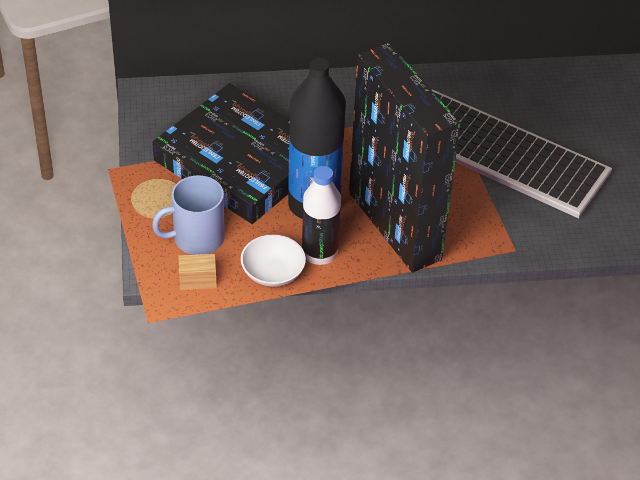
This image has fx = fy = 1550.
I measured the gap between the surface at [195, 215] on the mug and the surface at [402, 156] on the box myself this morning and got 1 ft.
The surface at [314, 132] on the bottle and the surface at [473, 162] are 1 ft apart.
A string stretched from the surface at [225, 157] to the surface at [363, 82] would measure 1 ft.
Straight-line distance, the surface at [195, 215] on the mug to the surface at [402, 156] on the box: 1 ft.
